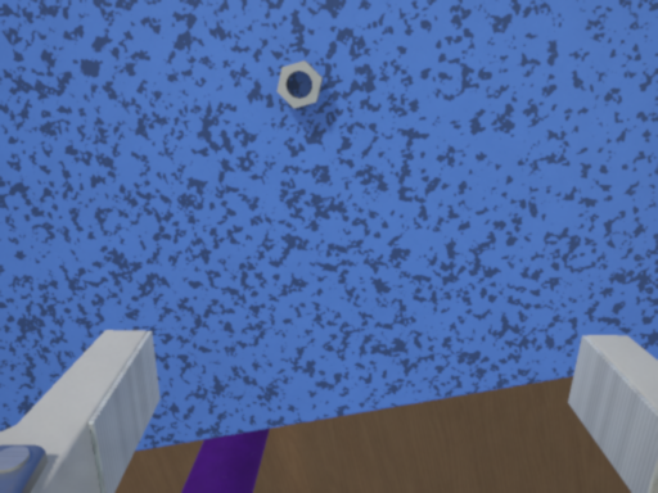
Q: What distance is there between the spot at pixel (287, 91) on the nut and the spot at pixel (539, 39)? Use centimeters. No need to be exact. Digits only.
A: 8
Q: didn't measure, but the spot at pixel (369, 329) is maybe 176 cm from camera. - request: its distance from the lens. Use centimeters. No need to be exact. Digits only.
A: 19
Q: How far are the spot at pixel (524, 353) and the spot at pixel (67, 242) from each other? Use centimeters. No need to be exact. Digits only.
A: 18
